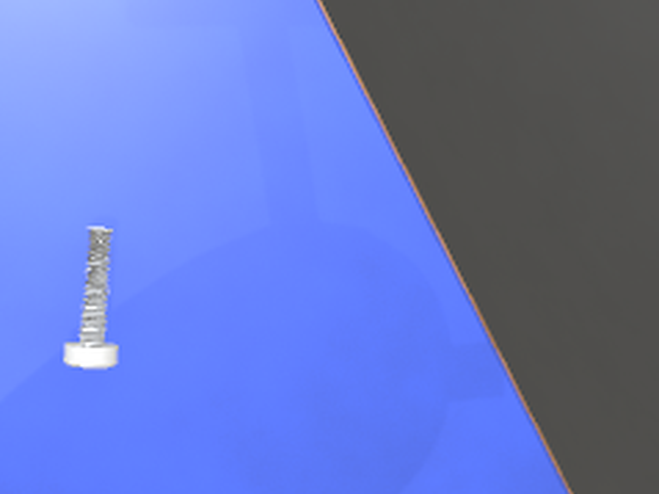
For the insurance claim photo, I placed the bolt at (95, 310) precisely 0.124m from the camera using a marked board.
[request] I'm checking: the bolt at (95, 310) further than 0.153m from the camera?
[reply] Nope.
